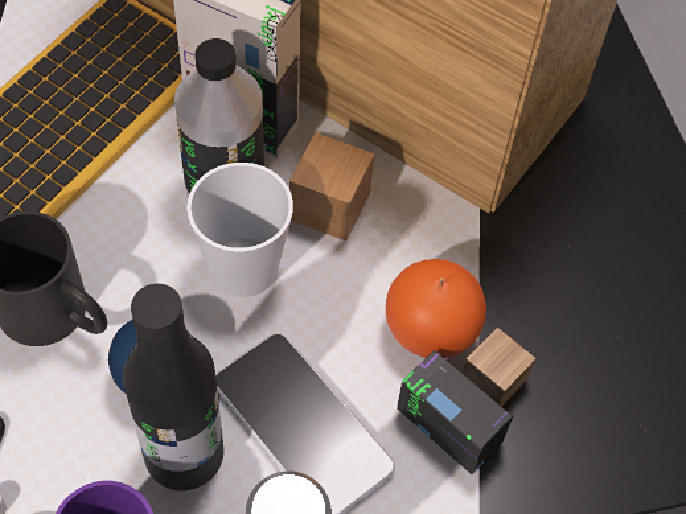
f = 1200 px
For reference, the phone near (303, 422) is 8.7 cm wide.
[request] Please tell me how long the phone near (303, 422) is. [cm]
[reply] Approx. 18 cm
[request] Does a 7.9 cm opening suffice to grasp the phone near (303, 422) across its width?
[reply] No
